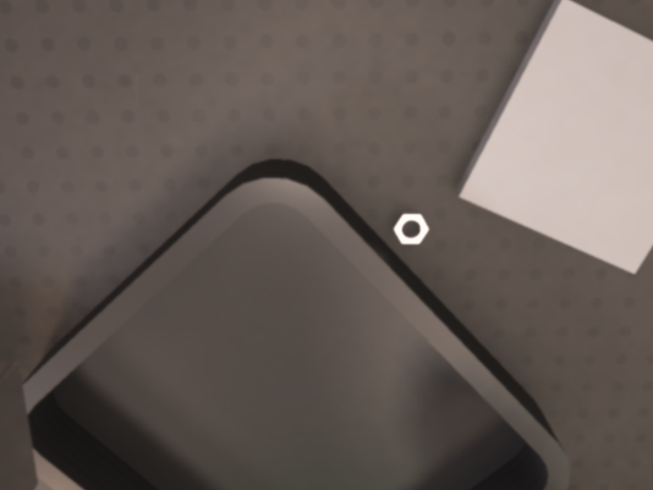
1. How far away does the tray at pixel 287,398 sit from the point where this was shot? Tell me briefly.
Approximately 243 mm.
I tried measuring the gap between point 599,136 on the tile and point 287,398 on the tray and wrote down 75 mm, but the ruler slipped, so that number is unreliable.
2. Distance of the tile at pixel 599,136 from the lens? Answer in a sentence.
It's roughly 209 mm from the lens.
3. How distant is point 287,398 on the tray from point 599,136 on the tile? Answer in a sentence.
It's about 139 mm.
